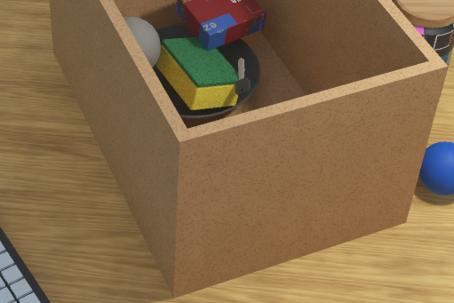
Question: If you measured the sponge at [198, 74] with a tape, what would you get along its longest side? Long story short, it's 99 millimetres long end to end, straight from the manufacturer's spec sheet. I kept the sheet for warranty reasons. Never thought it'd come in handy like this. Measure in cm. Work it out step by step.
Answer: True span: about 9.9 cm (from the question)
Answer: 9.9 cm
